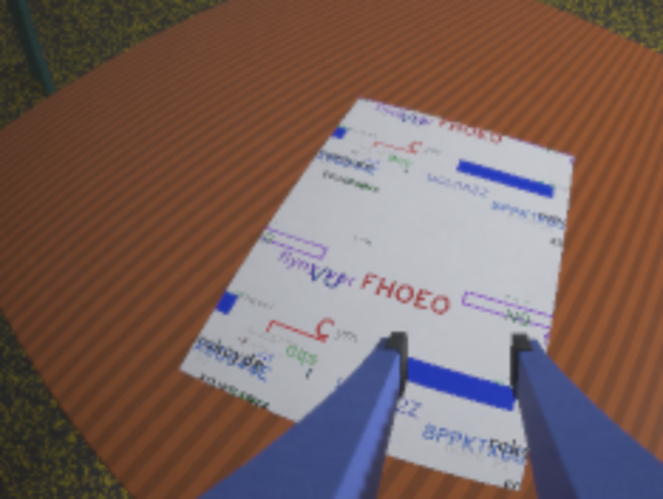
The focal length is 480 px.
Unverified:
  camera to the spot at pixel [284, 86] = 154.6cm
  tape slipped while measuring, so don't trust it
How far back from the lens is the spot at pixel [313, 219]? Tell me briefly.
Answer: In camera coordinates, the spot at pixel [313, 219] has a depth of 35.6cm.
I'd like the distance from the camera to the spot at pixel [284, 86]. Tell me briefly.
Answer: Relative to the camera, the spot at pixel [284, 86] sits at a depth of 46.7cm.
